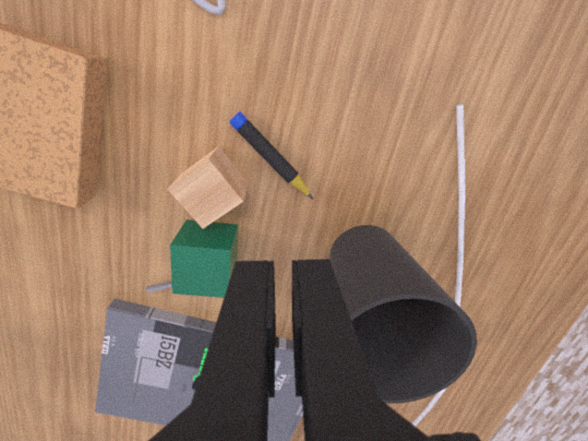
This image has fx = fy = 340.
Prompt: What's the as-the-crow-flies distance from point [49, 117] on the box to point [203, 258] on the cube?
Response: 13.5 centimeters

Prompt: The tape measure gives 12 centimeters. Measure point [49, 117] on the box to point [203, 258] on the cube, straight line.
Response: 12 centimeters

